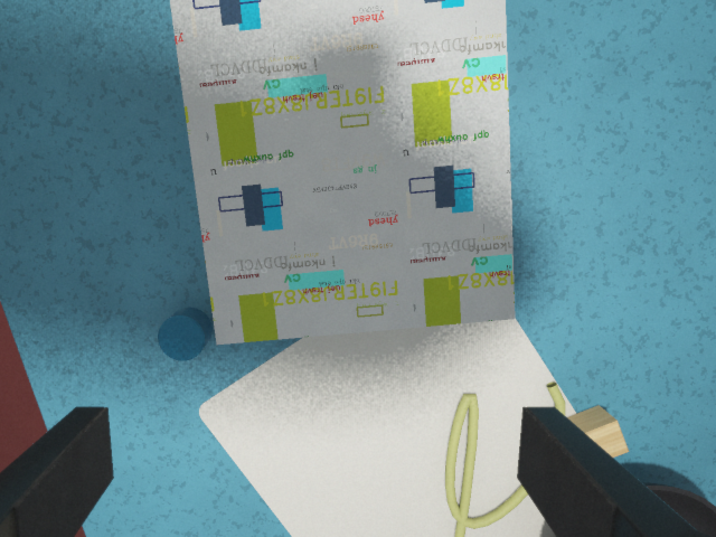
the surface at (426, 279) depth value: 0.279 m.
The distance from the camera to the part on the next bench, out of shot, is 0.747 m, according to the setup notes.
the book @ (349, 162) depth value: 0.266 m.
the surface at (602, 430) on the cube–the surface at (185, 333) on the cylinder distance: 0.259 m.
